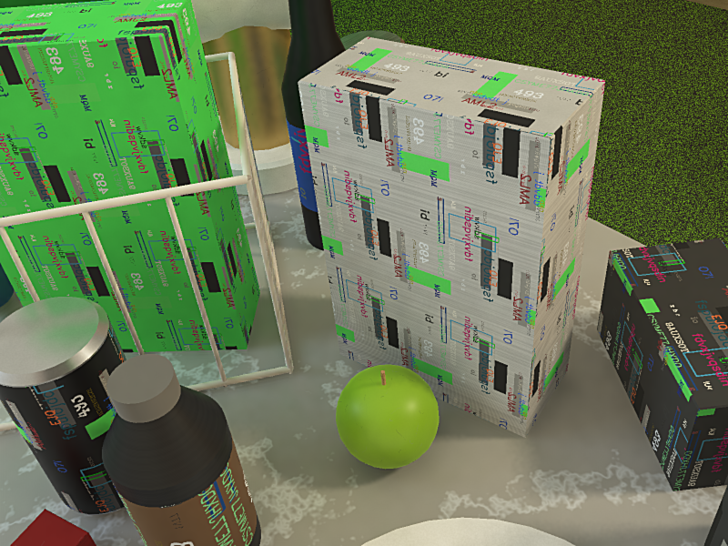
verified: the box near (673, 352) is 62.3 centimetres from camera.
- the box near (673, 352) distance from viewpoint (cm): 62.3
